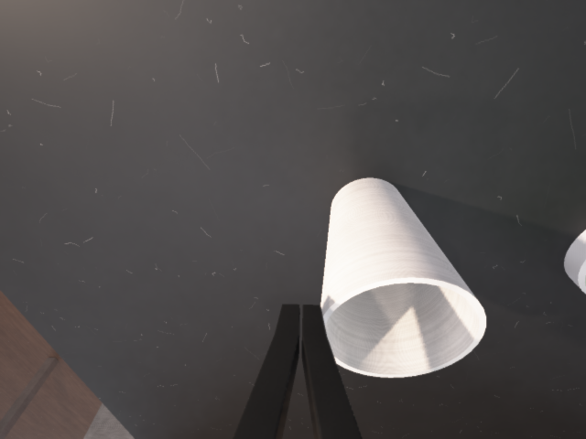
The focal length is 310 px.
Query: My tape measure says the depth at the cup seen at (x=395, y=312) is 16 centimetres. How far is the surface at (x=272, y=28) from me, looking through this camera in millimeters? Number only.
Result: 142
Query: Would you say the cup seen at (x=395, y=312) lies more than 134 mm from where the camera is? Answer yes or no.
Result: yes
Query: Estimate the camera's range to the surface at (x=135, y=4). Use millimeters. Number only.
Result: 140
